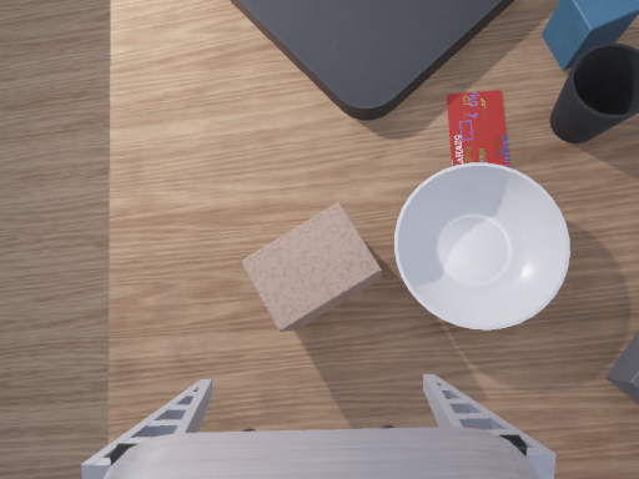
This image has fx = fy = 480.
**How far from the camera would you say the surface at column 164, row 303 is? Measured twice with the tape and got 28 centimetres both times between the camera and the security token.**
47.9 centimetres

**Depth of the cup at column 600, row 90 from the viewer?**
43.9 centimetres

